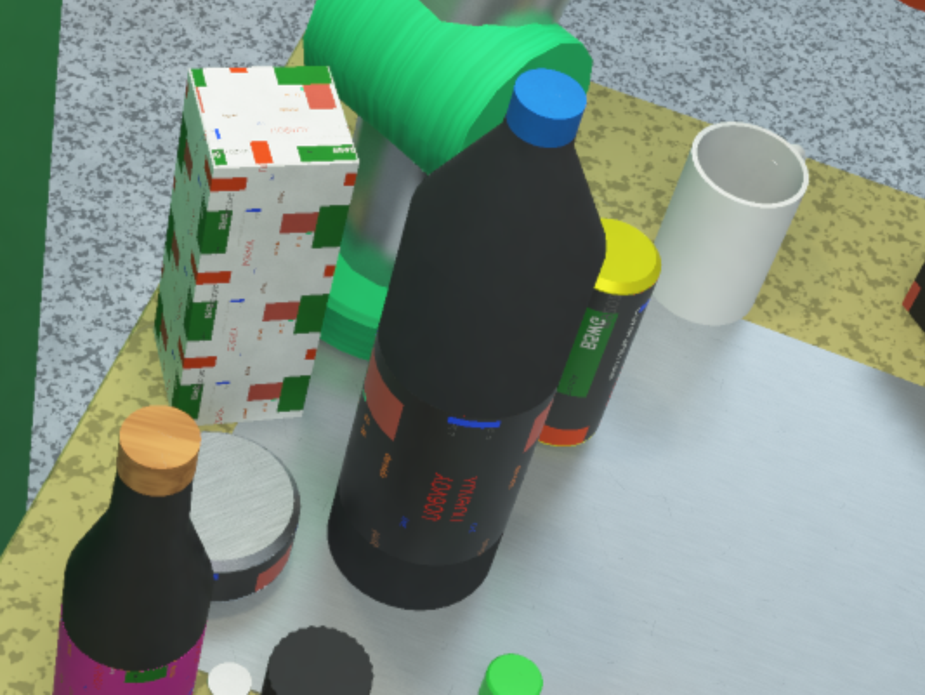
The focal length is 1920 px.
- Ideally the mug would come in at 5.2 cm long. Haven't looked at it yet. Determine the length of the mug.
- 12 cm
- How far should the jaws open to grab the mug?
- 6.9 cm
